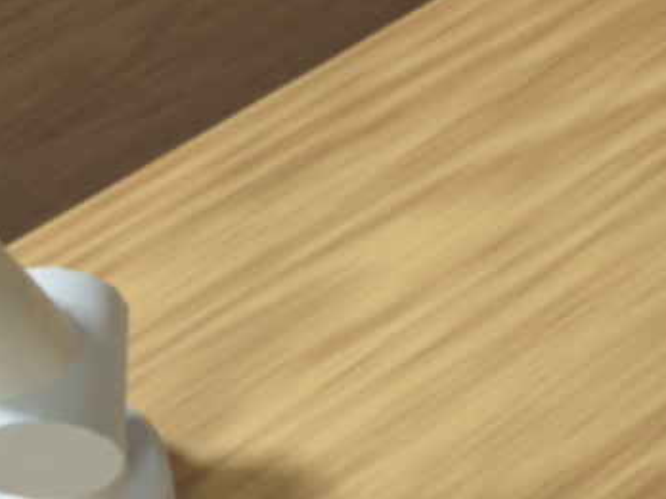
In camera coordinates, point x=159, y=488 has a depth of 0.649 m.
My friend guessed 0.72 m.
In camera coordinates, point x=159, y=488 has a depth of 0.649 m.
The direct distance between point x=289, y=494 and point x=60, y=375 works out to 0.148 m.
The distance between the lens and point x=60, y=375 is 0.568 m.
